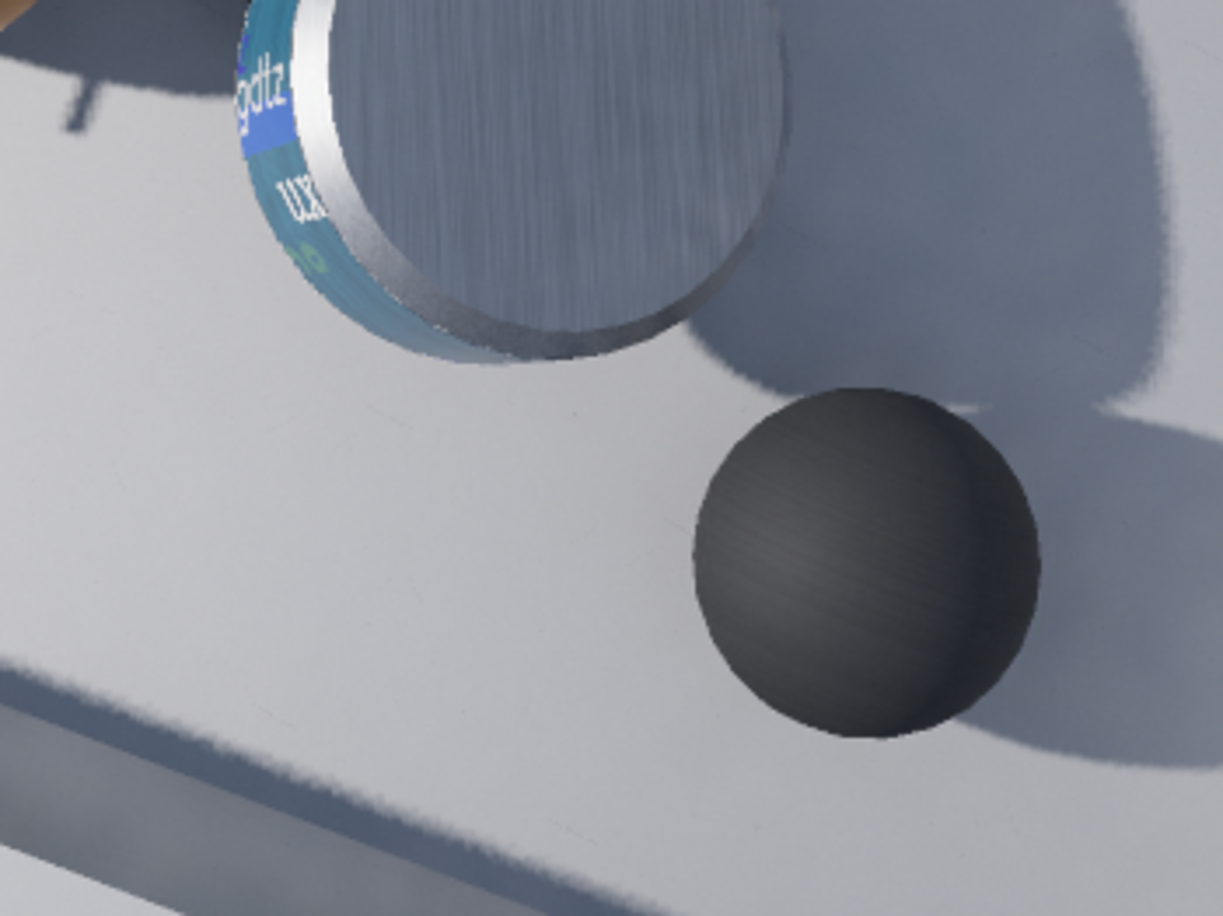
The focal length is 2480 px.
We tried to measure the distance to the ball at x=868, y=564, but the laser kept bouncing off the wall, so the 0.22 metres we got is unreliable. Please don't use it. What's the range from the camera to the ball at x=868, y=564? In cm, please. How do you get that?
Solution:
Physical size ≈ 5.5 cm
Edges: (742, 438), (992, 688)
Size in pixels = √((992 - 742)² + (688 - 438)²) = 354 px
Distance from the camera = focal length · physical size / size in pixels = 2480 · 5.5 / 354 = 38.5 cm
